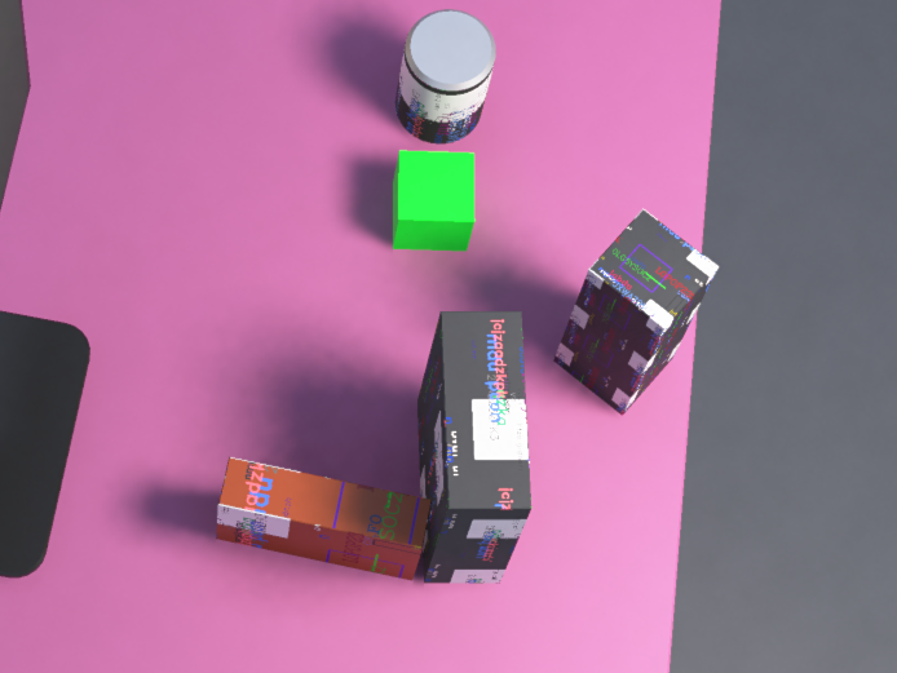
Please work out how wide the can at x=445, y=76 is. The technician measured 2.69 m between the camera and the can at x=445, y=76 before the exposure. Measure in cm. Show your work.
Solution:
Distance from the camera = 269.0 cm (from the question)
Edges: (401, 66), (487, 87)
Size in pixels = sqrt((487 - 401)**2 + (87 - 66)**2) = 89 px
Focal length ~ 2690 px
Real size = distance from the camera * size in pixels / focal length = 269.0 * 89 / 2690 = 8.9 cm
